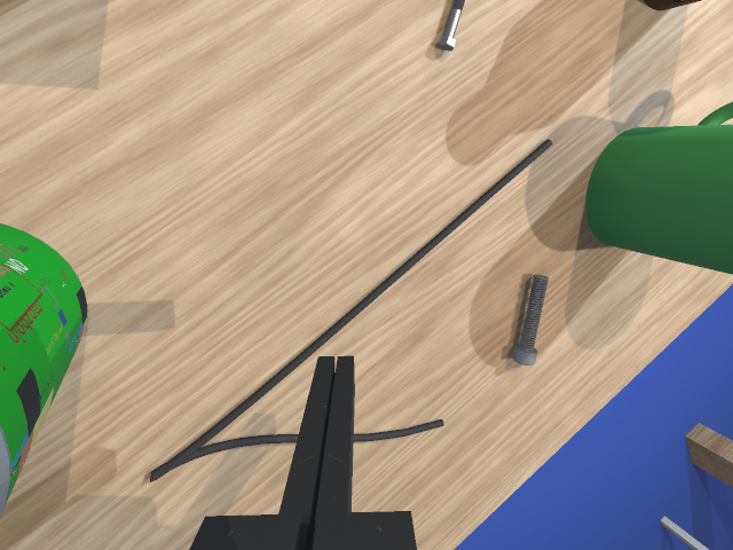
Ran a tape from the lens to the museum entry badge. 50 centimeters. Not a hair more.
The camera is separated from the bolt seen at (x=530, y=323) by 28.9 centimeters.
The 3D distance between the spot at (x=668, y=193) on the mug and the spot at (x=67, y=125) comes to 29.9 centimeters.
